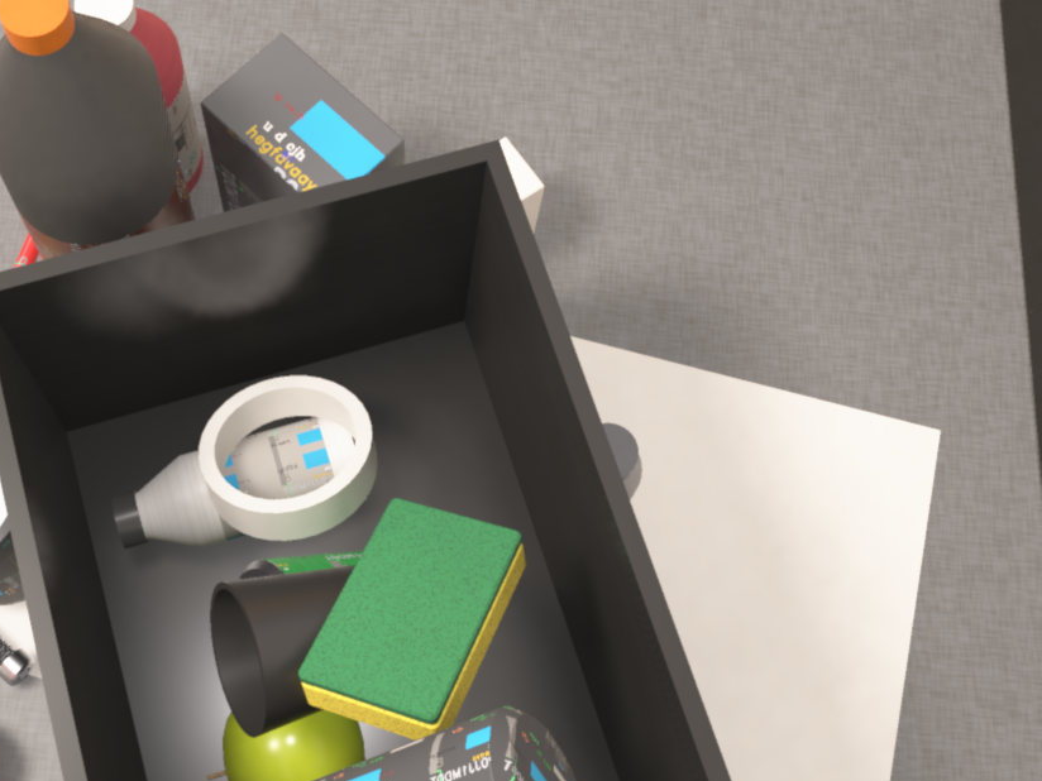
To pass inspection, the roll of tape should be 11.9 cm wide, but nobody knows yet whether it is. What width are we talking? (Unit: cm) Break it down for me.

Distance from the camera ≈ 83.8 cm
Endpoints: (203, 479), (372, 437)
Apparent size = √((372 - 203)² + (479 - 437)²) = 174 px
Focal length ≈ 1600 px
True size = distance from the camera · apparent size / focal length = 83.8 · 174 / 1600 = 9.1 cm
